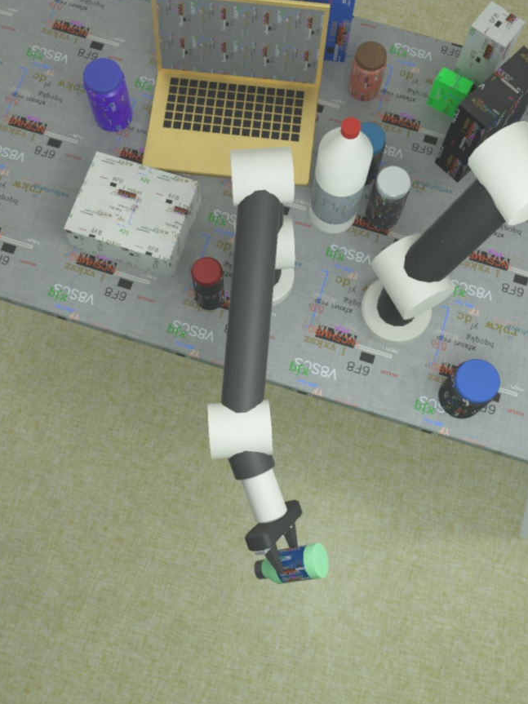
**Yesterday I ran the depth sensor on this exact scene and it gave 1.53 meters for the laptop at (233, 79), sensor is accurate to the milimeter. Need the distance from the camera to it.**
1.53 meters

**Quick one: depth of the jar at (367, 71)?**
1.45 meters

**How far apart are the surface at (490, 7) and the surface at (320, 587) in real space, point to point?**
1.26 meters

